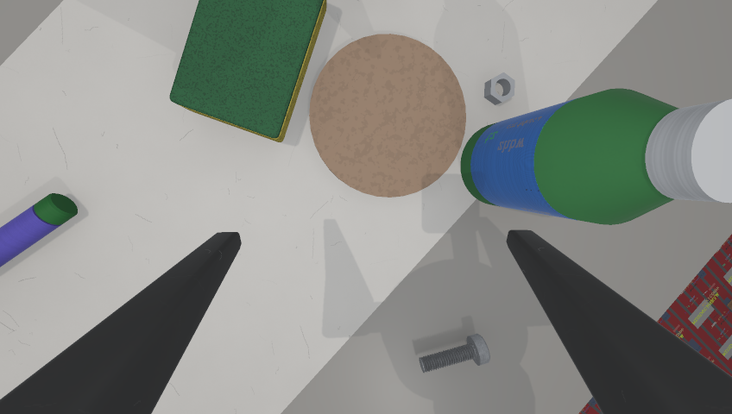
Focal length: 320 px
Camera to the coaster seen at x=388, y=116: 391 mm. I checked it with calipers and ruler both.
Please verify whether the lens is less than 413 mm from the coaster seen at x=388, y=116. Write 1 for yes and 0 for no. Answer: 1
